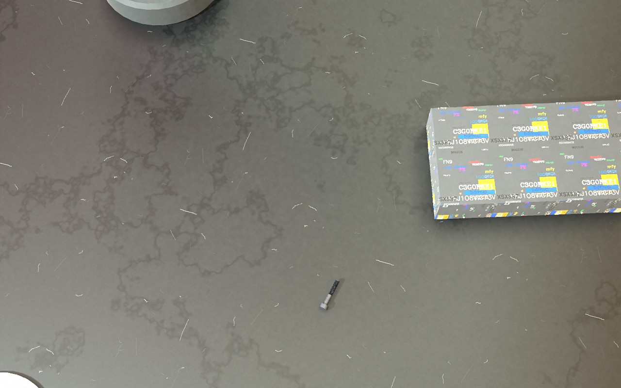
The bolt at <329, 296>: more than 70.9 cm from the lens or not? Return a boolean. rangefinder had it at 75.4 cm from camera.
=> true
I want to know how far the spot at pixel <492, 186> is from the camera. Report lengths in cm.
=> 74.6 cm
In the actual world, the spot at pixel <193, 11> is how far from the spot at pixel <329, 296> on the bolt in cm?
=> 35.8 cm
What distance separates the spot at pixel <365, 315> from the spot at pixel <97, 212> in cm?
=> 29.6 cm
